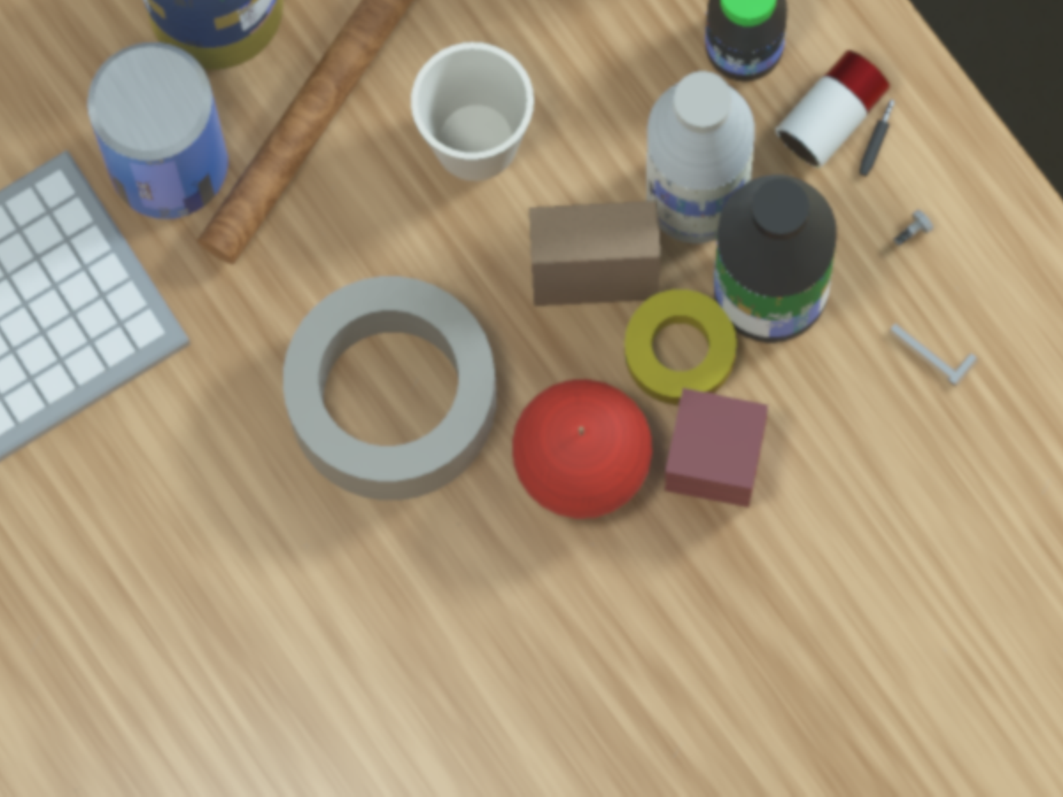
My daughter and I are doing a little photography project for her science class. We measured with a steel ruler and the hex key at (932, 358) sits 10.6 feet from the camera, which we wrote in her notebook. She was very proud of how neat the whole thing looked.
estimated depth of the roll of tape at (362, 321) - 10.5 feet
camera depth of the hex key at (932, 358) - 10.6 feet
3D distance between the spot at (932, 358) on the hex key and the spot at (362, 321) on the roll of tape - 1.2 feet
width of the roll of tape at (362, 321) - 0.4 feet
